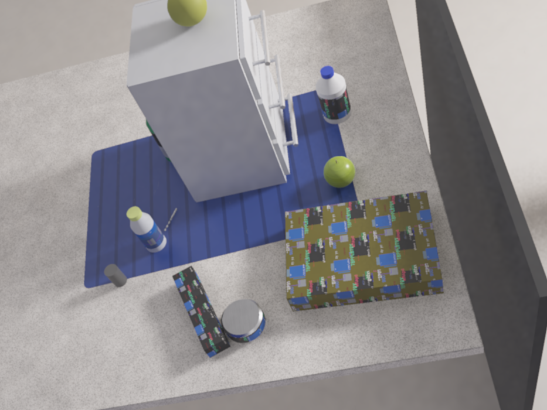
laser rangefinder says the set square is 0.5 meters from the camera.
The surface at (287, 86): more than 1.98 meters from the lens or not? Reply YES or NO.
NO
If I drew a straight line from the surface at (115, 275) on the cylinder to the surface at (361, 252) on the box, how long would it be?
Around 0.53 meters
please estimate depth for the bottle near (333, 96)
Around 1.51 meters
